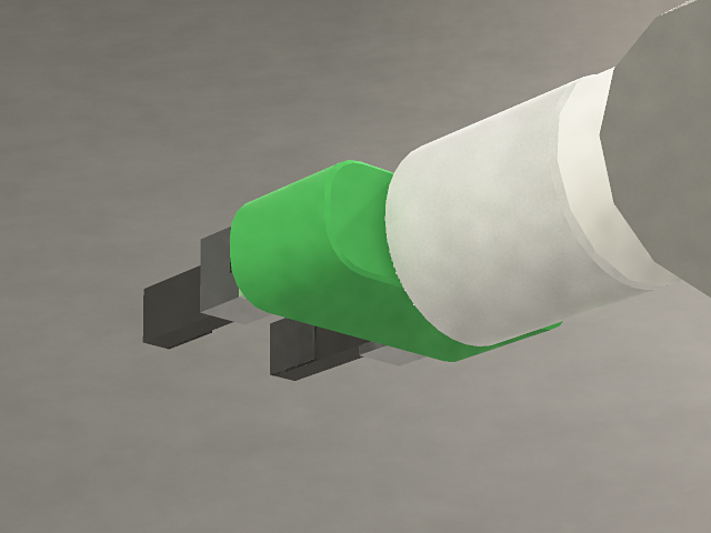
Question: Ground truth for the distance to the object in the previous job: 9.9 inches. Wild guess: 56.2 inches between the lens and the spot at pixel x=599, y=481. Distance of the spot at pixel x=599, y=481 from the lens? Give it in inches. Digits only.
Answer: 53.8

